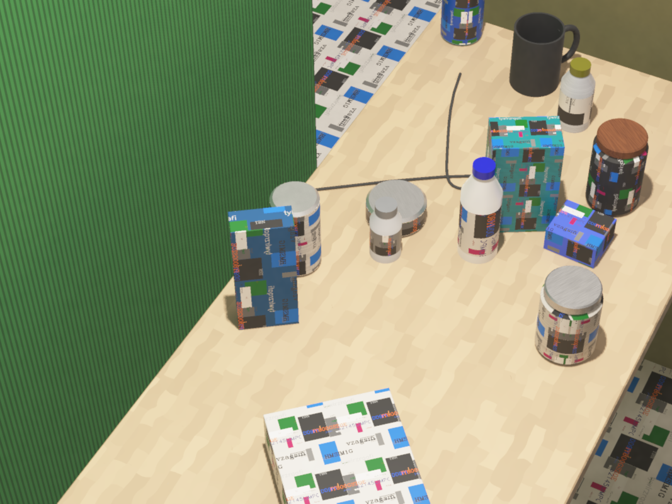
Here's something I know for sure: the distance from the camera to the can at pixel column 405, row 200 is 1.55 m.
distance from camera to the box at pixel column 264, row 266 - 1.41 m
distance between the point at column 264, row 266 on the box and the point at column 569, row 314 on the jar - 0.28 m
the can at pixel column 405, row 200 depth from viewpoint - 1.55 m
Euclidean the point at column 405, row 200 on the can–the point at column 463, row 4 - 0.28 m
